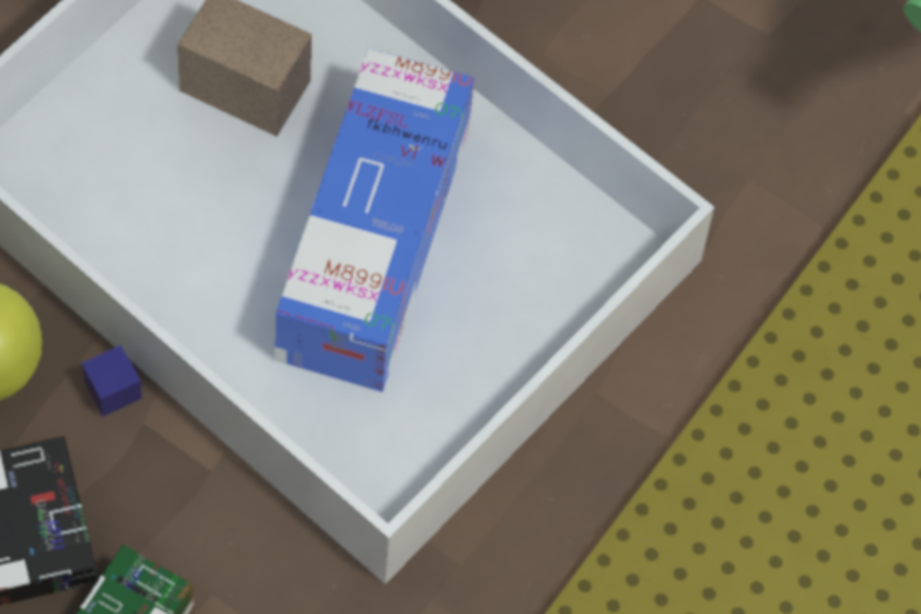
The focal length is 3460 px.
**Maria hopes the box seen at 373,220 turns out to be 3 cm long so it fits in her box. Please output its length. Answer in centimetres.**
21 cm or so.

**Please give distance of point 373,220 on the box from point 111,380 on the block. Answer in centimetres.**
Just about 19 cm.

